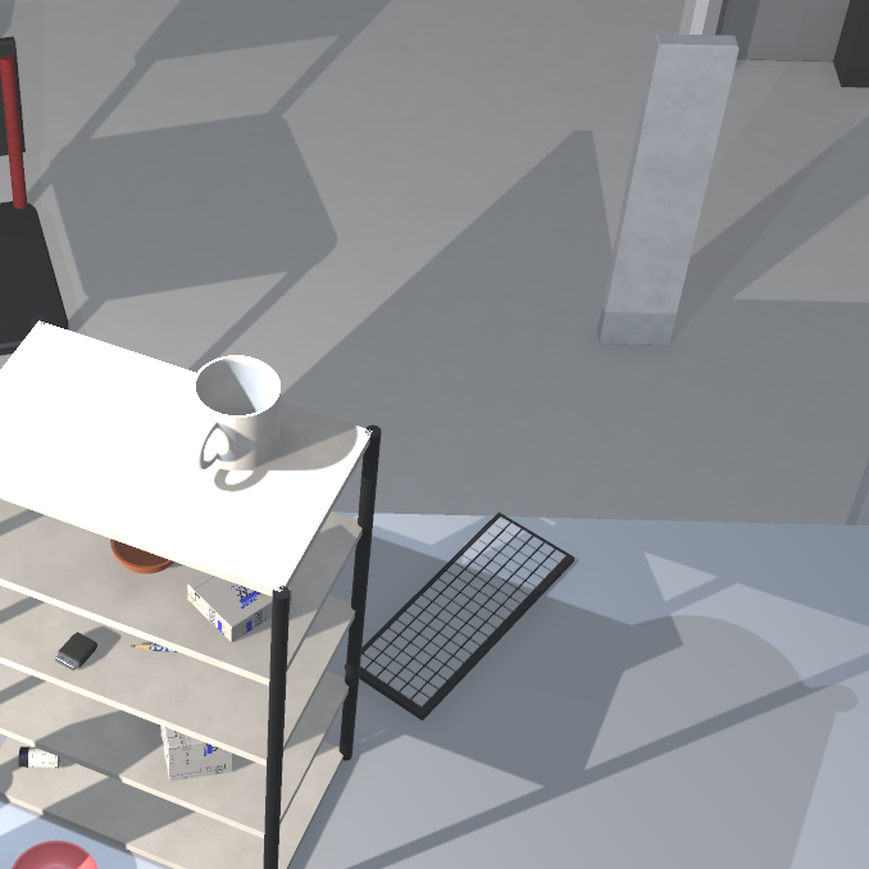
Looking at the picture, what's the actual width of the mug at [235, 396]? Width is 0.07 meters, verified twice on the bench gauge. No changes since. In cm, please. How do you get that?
Actual size = 7.0 cm (as stated)
Answer: 7.0 cm
